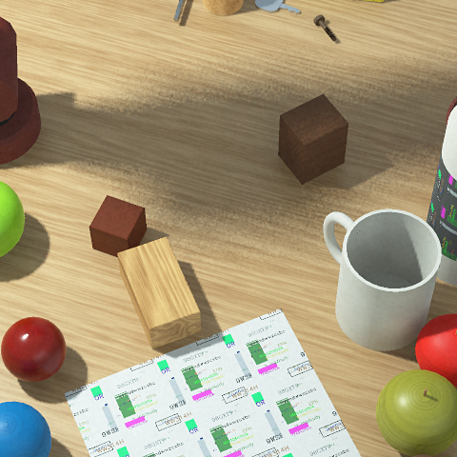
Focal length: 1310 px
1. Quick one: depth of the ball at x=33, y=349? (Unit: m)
1.11m
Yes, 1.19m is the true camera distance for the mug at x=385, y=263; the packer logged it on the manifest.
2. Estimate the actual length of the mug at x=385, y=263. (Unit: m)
0.129m
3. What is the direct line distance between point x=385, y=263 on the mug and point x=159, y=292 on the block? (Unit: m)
0.209m
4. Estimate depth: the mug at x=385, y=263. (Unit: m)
1.19m
